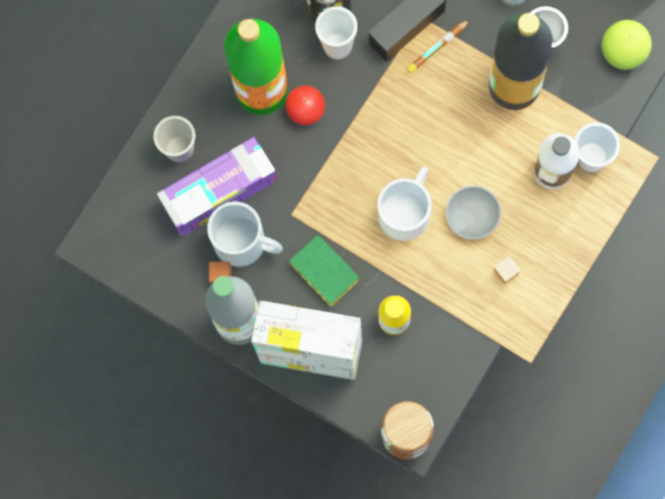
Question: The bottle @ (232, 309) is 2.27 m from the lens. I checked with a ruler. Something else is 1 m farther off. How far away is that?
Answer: 3.27 m.

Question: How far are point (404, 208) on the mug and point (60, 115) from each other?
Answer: 0.96 m.

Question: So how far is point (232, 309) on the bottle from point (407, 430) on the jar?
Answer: 0.28 m.

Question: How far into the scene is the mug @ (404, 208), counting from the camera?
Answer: 2.48 m.

